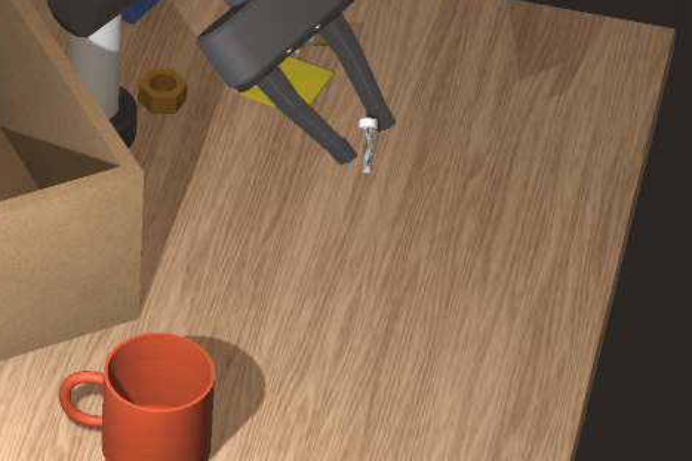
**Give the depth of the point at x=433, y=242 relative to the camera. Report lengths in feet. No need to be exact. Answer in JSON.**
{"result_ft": 11}

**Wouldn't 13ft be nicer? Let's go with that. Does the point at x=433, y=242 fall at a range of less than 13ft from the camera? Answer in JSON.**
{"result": true}

